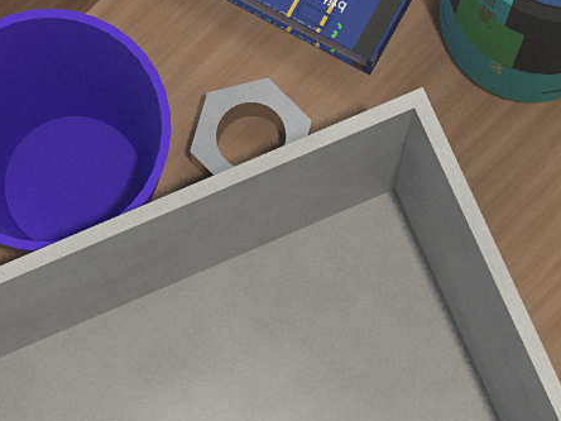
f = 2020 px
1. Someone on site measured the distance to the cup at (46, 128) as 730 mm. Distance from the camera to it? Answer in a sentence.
That's 730 mm.
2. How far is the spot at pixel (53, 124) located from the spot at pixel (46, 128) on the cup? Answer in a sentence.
I get 3 mm.
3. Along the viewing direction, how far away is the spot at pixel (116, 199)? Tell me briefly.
725 mm from the camera.
